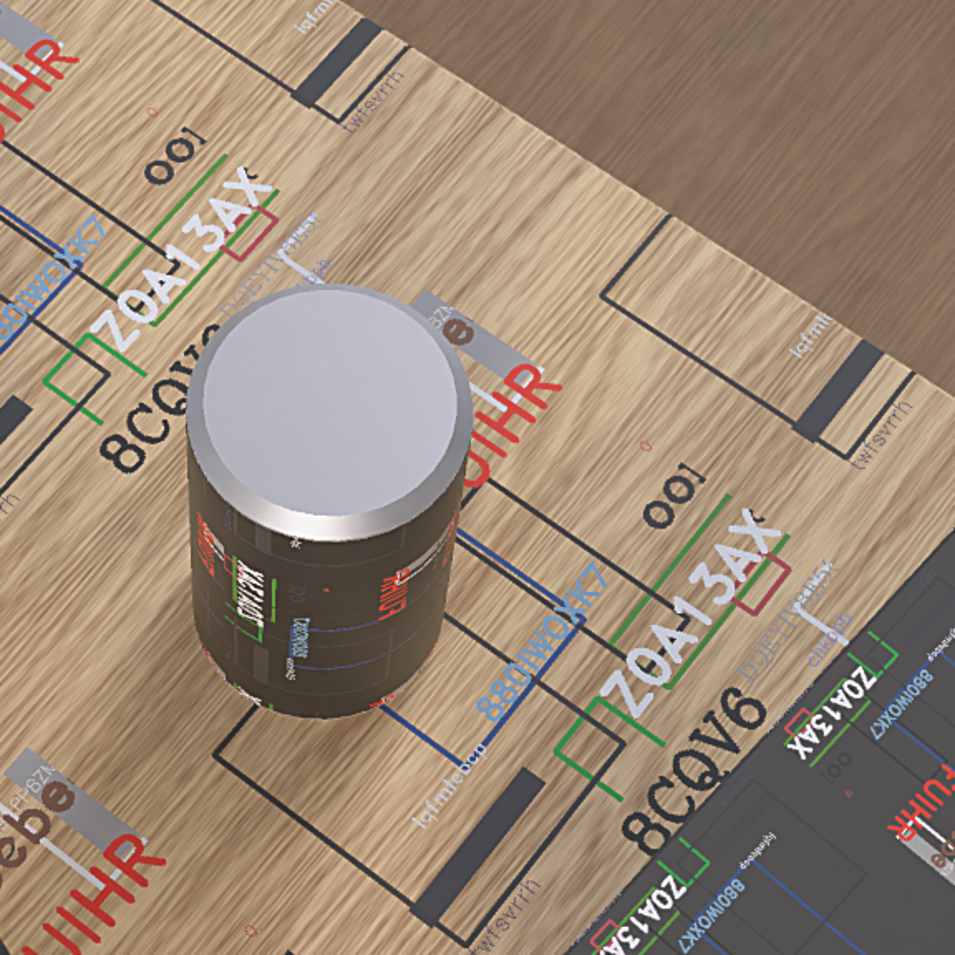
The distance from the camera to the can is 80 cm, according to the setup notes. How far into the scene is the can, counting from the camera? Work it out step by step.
Depth ≈ 80.0 cm (your figure)
Answer: 80.0 cm
